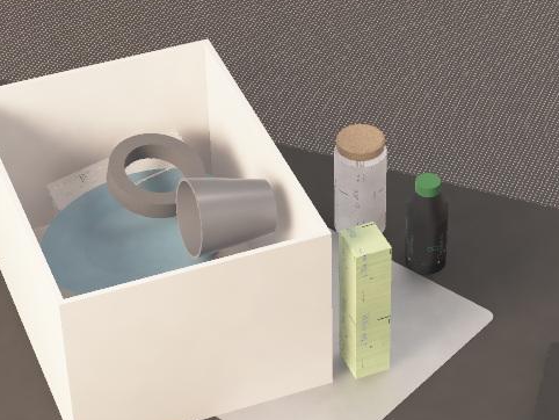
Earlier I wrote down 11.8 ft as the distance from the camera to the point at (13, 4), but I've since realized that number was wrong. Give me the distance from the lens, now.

About 13.6 ft.

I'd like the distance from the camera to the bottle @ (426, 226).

About 7.5 ft.

